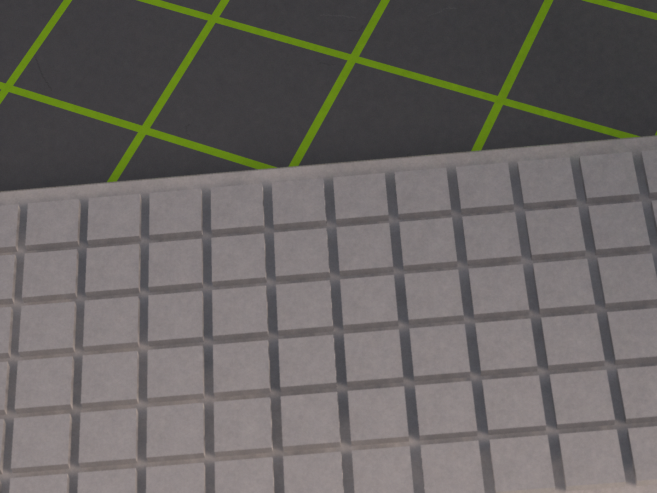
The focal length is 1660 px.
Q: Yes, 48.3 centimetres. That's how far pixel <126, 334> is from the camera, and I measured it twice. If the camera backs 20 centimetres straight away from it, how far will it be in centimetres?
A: 68.3
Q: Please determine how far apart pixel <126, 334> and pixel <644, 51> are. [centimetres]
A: 20
